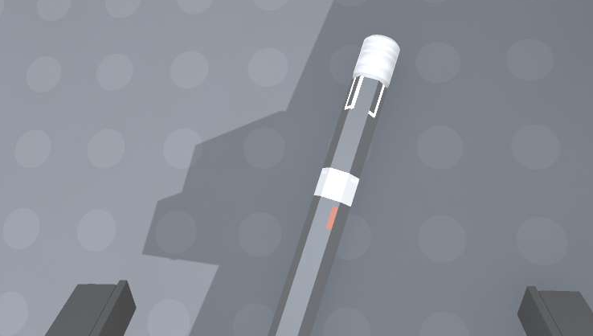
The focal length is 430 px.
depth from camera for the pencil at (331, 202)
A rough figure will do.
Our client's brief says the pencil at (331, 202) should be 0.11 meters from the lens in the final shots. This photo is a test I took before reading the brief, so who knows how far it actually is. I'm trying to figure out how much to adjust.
Roughly 0.12 meters
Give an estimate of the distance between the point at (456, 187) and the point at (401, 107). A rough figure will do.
Roughly 0.03 meters
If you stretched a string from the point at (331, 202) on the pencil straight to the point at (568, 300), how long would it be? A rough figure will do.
Roughly 0.06 meters
